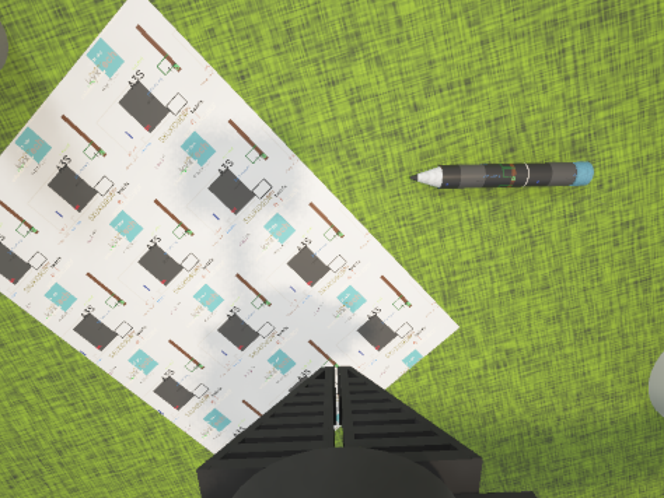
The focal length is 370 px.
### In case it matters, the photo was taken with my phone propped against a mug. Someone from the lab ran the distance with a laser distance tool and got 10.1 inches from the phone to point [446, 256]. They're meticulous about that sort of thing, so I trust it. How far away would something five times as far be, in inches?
50.5 inches.

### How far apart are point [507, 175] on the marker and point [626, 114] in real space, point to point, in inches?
3.6 inches.

